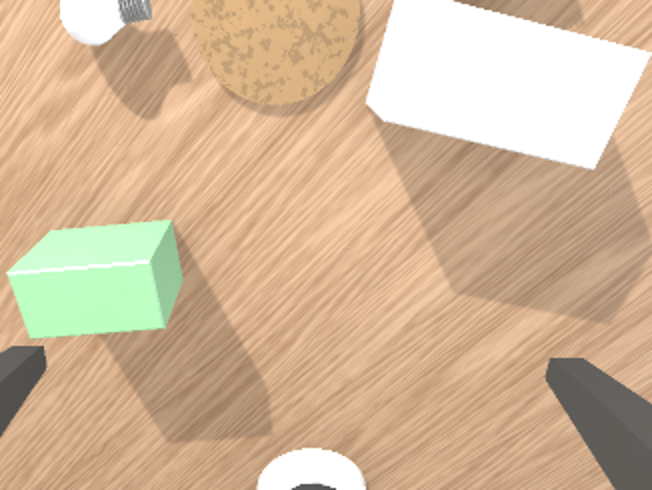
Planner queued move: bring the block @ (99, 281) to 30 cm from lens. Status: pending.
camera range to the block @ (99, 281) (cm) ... 27
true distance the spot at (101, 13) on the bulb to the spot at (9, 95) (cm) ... 8
